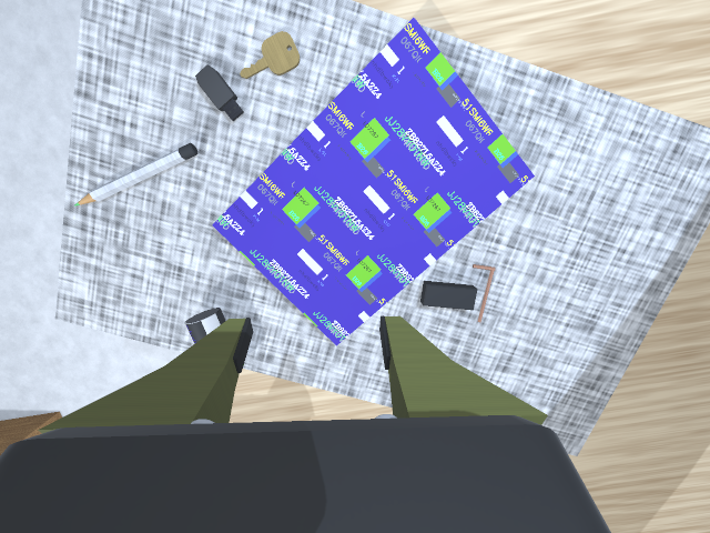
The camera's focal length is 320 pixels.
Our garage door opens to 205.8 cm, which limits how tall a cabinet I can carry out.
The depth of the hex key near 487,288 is 30.6 cm.
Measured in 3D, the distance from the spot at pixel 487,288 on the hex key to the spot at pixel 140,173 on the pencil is 32.9 cm.
